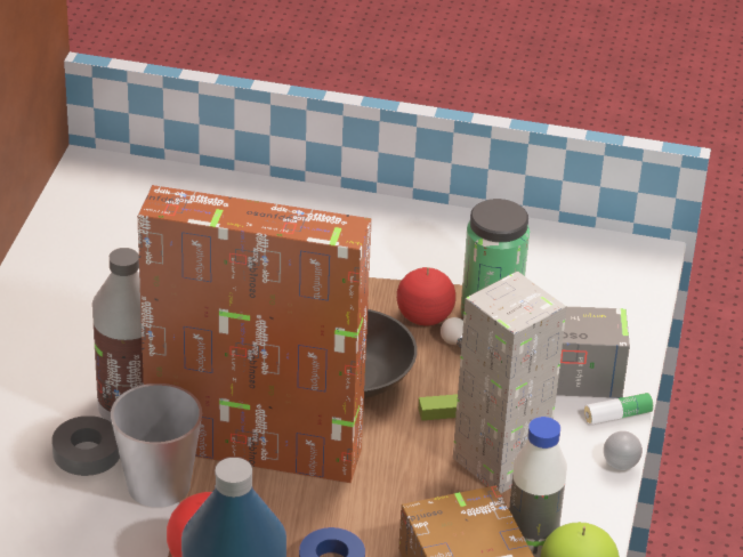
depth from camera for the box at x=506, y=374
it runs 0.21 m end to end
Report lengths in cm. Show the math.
Physical span ≈ 21.0 cm (from the question)
Opposite edges: (495, 483), (519, 272)
Span in pixels = √((519 - 495)² + (483 - 272)²) = 212 px
Focal length ≈ 2280 px
Distance from the camera = focal length · physical span / span in pixels = 2280 · 21.0 / 212 = 225.8 cm
